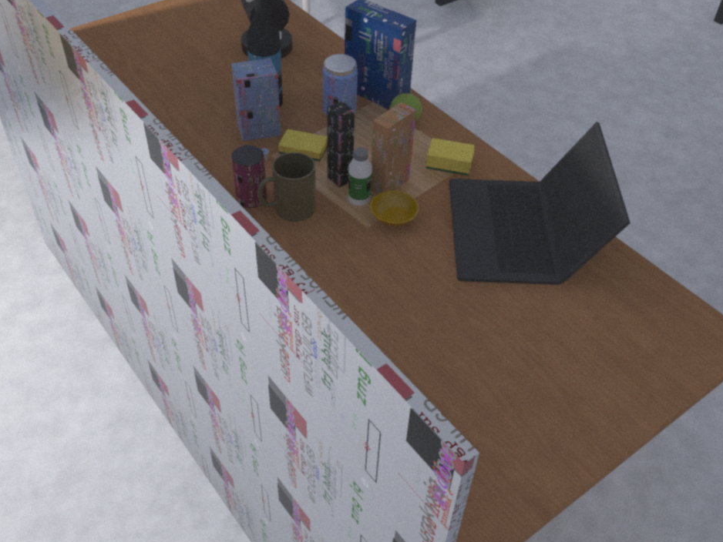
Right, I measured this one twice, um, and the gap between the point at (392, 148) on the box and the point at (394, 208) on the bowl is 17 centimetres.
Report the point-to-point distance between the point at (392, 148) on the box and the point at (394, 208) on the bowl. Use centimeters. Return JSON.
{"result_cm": 17}
